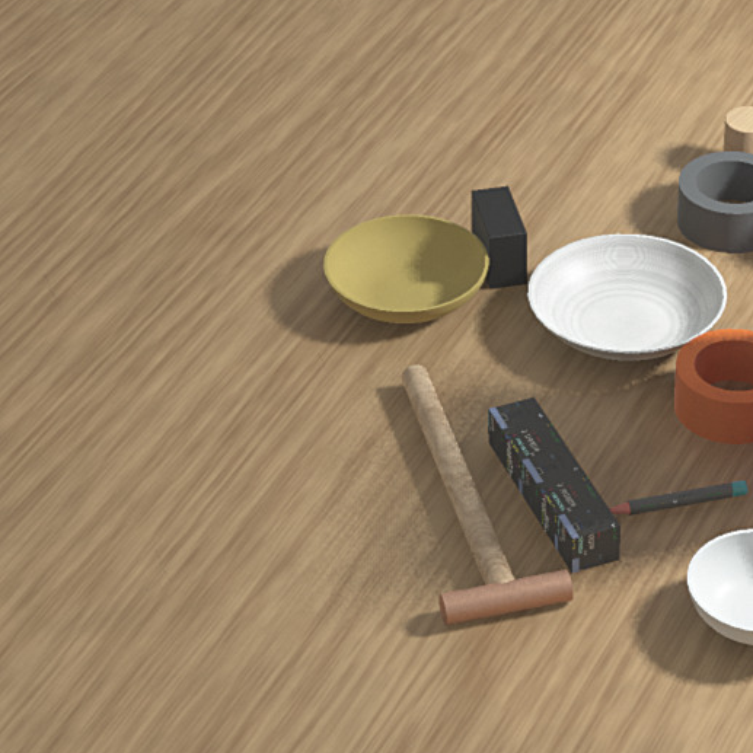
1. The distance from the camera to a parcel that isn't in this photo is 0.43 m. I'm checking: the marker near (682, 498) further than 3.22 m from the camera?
No.
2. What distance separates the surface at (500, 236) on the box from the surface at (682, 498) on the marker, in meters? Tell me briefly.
It's about 0.37 m.
